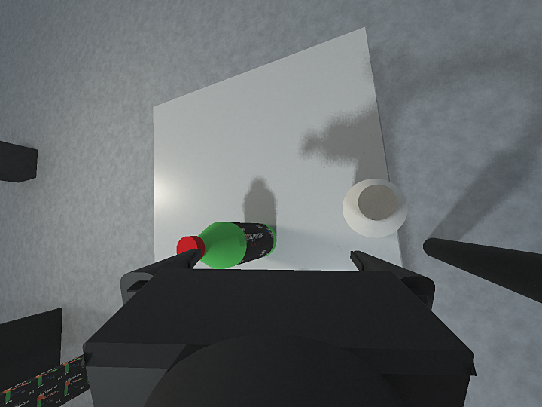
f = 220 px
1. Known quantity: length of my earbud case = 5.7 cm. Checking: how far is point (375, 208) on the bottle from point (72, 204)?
around 279.7 cm
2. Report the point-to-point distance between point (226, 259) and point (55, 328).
around 272.2 cm
